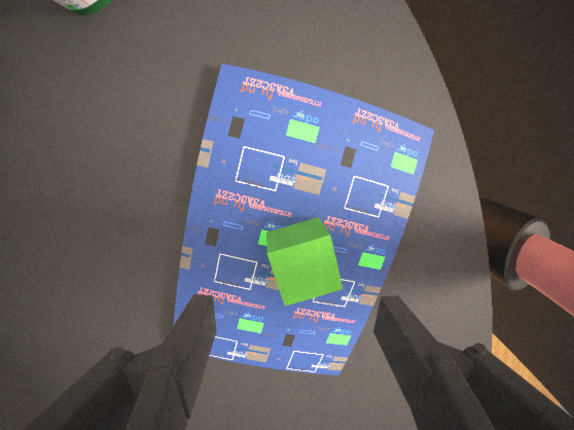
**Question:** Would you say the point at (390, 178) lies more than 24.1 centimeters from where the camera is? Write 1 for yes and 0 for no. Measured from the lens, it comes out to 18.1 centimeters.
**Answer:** 0

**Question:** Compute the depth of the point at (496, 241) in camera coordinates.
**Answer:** 22.6 centimeters

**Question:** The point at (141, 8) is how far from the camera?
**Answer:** 14.8 centimeters

